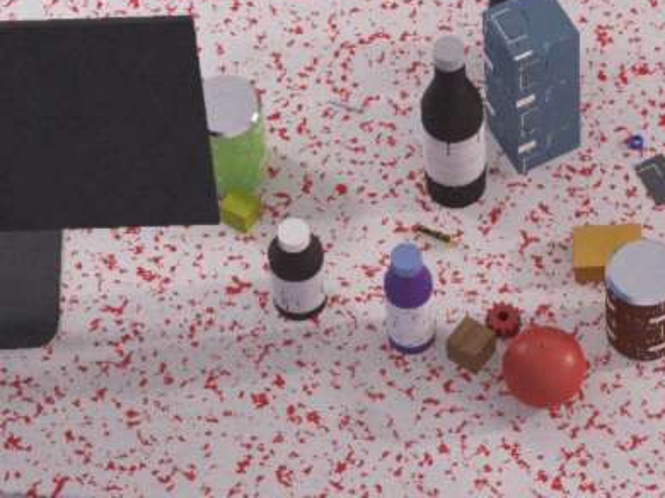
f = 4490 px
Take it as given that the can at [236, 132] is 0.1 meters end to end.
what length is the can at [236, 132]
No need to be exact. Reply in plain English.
0.1 meters.
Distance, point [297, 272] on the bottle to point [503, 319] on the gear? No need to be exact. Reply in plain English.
0.2 meters
